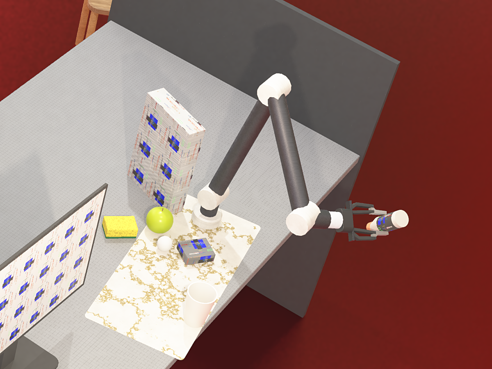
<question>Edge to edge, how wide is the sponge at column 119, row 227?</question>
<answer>Around 0.06 metres across.</answer>
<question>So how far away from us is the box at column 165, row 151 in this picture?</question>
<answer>The camera is 4.37 metres from the box at column 165, row 151.</answer>
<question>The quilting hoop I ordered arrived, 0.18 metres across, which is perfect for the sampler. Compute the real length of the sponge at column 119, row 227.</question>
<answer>0.1 metres, roughly.</answer>
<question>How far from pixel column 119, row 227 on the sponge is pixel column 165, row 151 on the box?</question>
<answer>They're about 0.25 metres apart.</answer>
